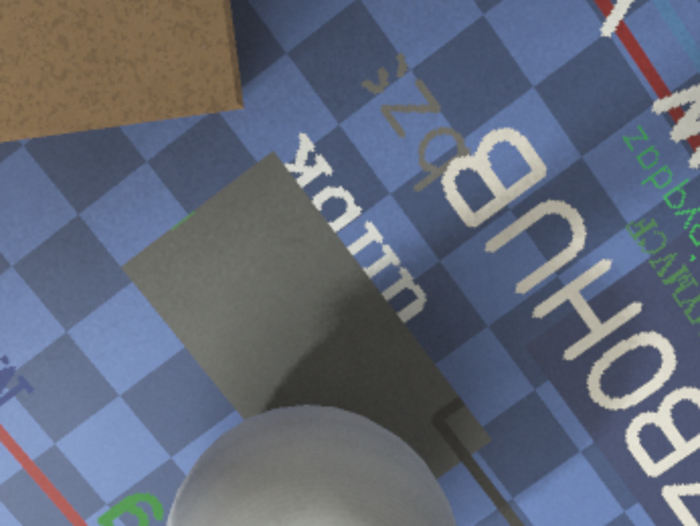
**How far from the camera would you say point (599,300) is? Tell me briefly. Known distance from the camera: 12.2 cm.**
According to the information above, 12.2 cm.

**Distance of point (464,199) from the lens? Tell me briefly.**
Depth: 11.6 cm.

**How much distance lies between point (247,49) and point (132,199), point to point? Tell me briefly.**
2.4 cm

